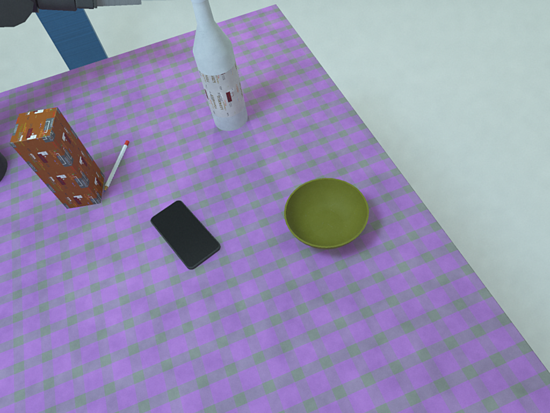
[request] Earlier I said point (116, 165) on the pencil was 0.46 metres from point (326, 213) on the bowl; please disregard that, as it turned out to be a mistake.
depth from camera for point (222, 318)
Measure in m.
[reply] approx. 0.721 metres
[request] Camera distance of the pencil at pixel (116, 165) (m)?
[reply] approx. 0.938 metres
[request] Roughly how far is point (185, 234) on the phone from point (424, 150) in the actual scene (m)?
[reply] approx. 1.492 metres
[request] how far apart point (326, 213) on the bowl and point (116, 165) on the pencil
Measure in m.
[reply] approx. 0.462 metres
